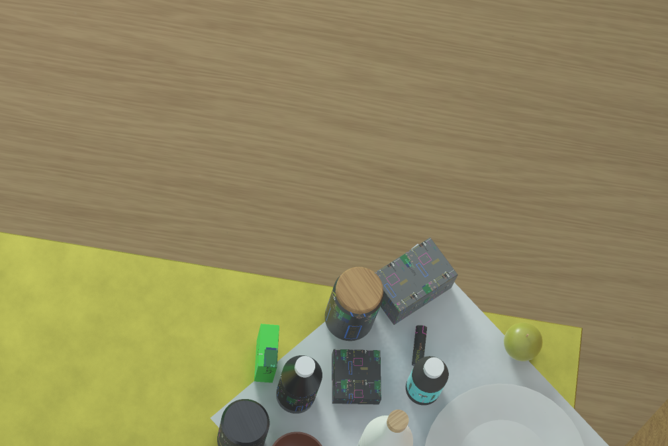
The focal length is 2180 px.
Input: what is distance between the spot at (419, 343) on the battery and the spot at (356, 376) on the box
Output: 0.12 m.
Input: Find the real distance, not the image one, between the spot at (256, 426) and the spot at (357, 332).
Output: 0.25 m.
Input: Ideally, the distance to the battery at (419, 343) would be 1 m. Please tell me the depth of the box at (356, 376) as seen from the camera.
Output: 3.43 m.
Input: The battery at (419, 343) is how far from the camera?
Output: 3.48 m.
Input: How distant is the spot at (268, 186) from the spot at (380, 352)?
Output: 1.16 m.
